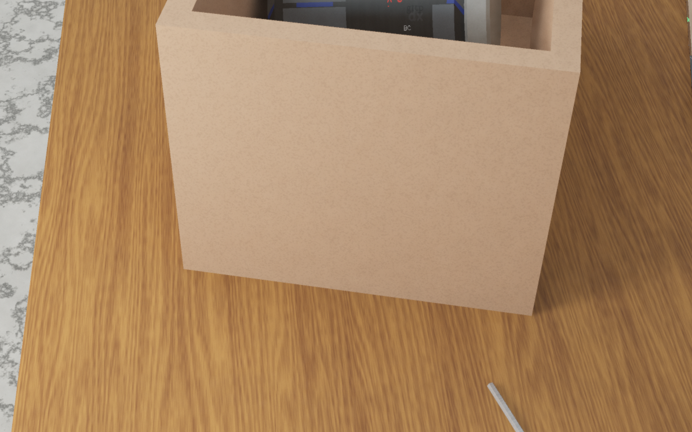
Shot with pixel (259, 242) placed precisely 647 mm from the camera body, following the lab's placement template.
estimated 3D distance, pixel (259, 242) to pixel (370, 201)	74 mm
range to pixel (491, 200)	597 mm
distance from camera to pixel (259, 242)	647 mm
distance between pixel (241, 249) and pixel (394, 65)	160 mm
